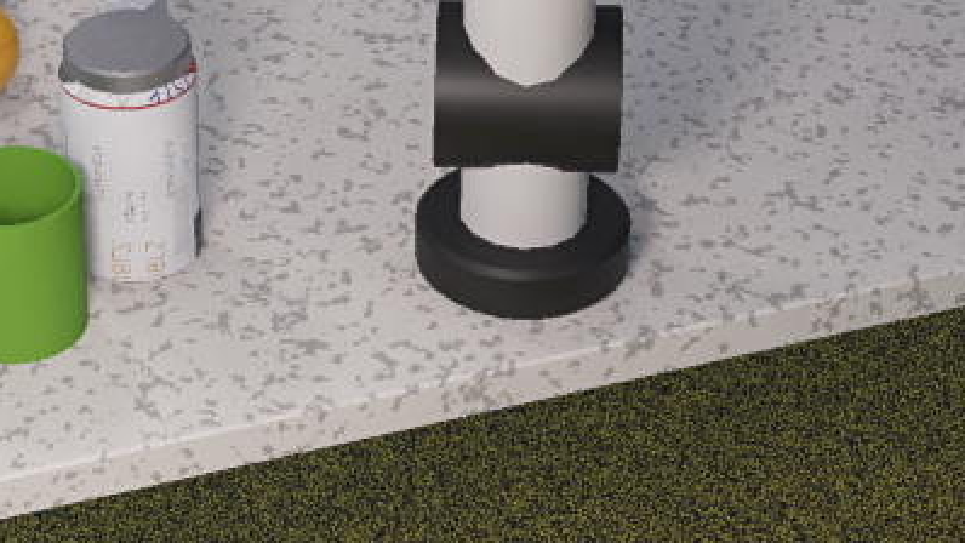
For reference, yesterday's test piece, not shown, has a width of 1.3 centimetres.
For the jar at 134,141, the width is 8 centimetres.
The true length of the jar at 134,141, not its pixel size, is 16 centimetres.
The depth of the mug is 163 centimetres.
